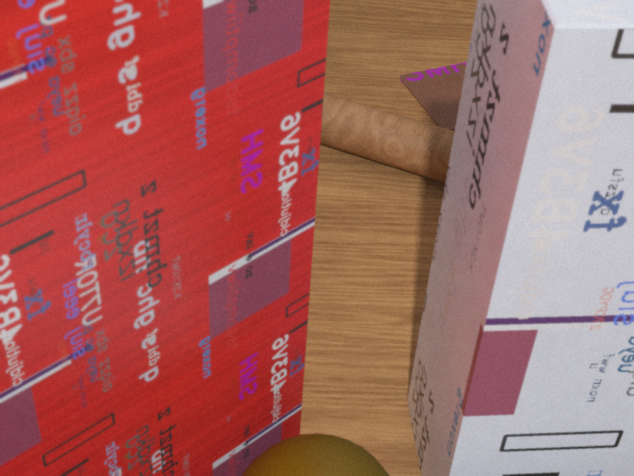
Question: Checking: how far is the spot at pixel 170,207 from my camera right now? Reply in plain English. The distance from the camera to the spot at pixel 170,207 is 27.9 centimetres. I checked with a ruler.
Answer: The z-distance from the camera to the spot at pixel 170,207 is 27.9 centimetres.

